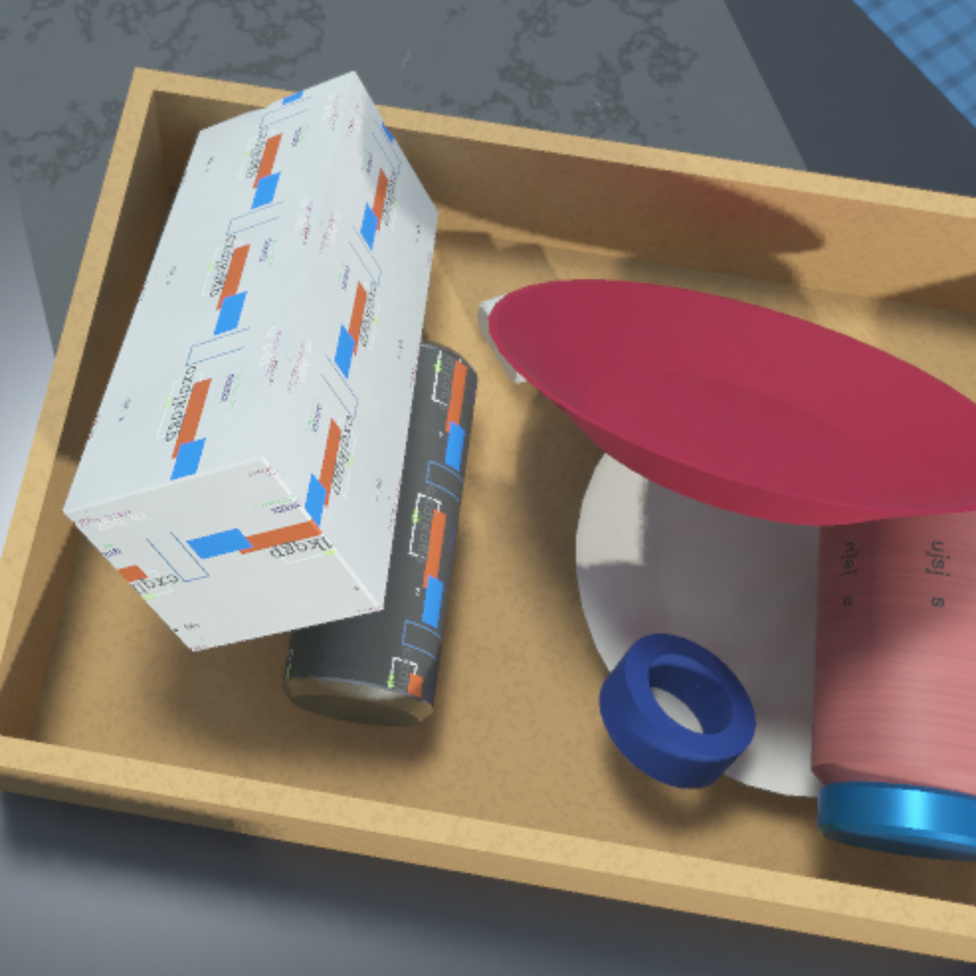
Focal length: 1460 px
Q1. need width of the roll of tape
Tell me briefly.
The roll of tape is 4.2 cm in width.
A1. 4.2 cm wide.

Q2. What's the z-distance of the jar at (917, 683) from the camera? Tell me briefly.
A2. The depth is 40 cm.

